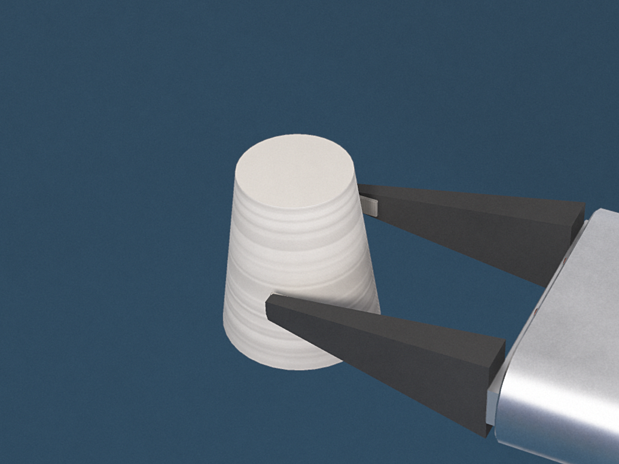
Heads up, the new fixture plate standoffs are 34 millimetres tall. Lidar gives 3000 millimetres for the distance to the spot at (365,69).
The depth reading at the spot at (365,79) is 2976 millimetres.
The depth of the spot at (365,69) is 3000 millimetres.
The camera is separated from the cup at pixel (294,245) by 718 millimetres.
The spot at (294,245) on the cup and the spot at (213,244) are 1909 millimetres apart.
